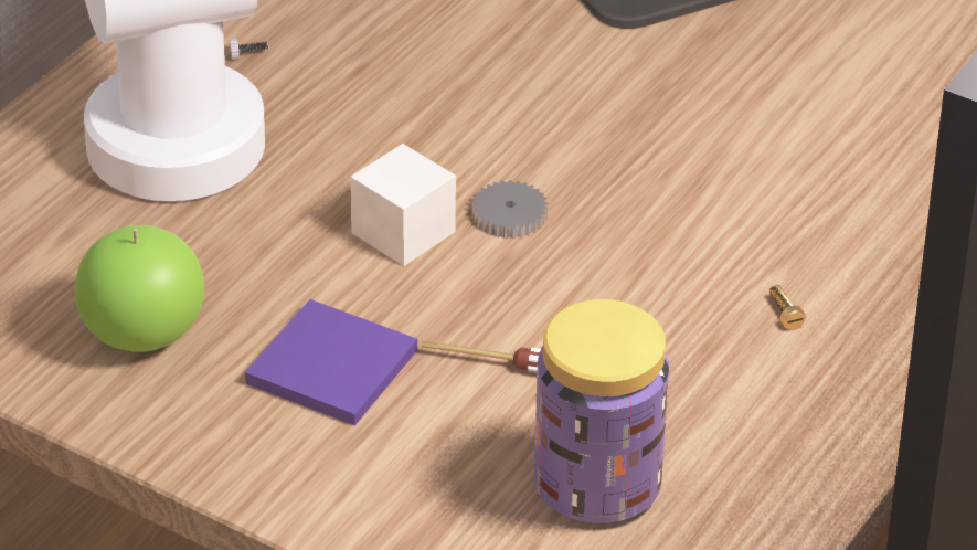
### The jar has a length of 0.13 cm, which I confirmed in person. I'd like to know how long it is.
Roughly 0.13 meters. The 0.13 cm figure must have the wrong number or unit.

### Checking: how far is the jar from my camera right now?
1.7 meters

